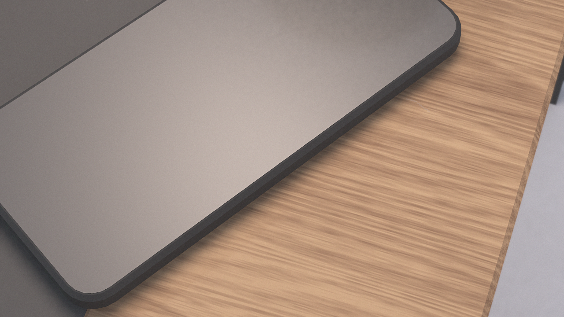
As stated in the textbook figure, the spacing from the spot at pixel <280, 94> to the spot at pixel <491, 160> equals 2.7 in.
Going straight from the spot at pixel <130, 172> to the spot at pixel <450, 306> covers 4.1 in.
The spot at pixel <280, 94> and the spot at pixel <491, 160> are 2.7 in apart.
